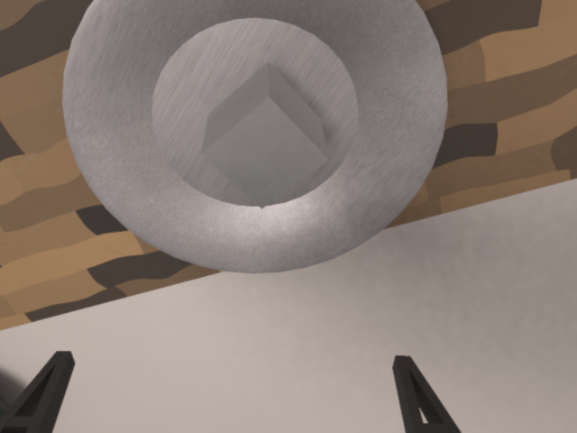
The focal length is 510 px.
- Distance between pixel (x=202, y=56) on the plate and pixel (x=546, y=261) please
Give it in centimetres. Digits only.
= 24.8
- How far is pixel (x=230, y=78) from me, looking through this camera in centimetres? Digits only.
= 24.9
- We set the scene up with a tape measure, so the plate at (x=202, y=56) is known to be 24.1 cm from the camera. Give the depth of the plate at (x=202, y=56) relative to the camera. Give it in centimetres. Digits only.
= 24.1
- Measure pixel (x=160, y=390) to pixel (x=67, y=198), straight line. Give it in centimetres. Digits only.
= 19
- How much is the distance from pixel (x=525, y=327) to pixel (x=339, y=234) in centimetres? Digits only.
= 17.2
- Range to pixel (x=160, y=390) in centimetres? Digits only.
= 40.4
